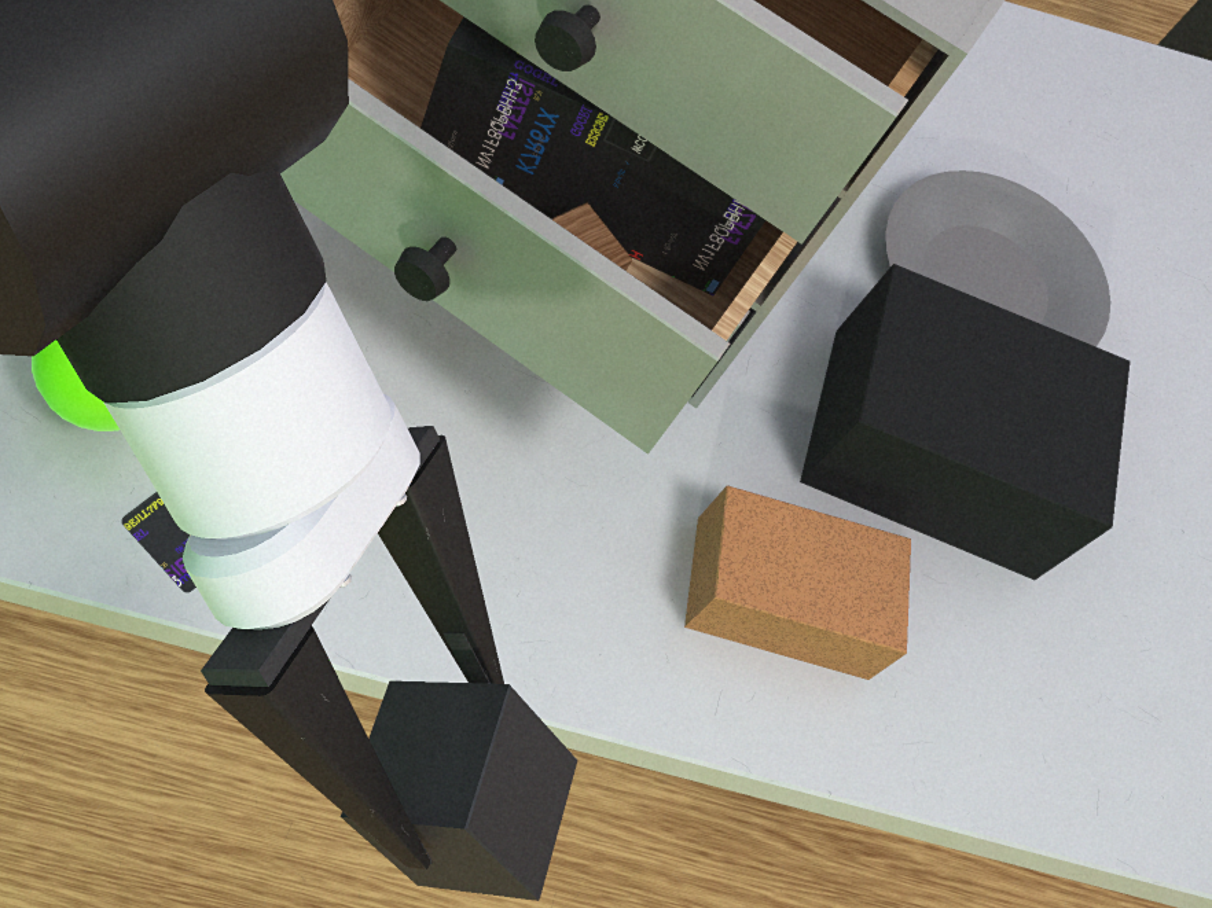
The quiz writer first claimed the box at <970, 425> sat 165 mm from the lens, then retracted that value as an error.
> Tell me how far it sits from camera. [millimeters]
approximately 842 mm
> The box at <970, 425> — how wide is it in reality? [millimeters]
approximately 167 mm
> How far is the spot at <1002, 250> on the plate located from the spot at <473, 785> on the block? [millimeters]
approximately 704 mm
